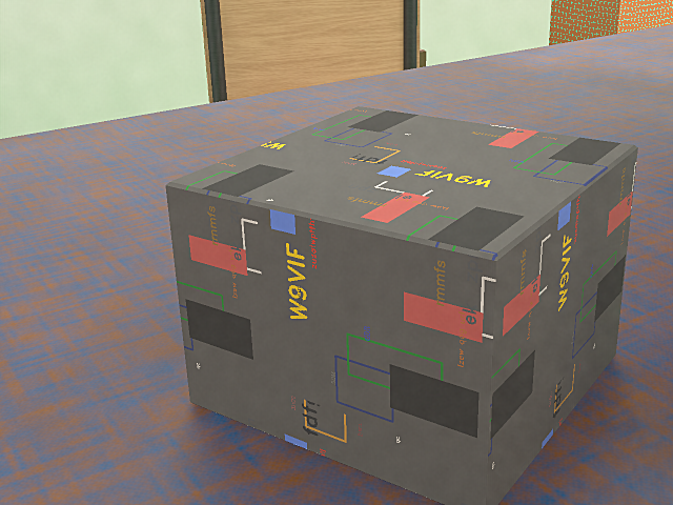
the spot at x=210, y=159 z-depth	430mm
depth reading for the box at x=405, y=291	178mm
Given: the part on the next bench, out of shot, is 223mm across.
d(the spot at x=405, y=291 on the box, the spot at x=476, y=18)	3661mm
